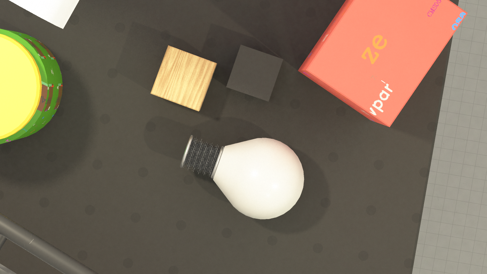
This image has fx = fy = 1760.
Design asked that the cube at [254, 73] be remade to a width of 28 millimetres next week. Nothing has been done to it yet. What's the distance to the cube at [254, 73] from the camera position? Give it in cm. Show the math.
Real span ≈ 3.2 cm
Edges: (233, 65), (275, 80)
Span in pixels = √((275 - 233)² + (80 - 65)²) = 45 px
Distance from the camera = focal length · real span / span in pixels = 1760 · 3.2 / 45 = 125.2 cm
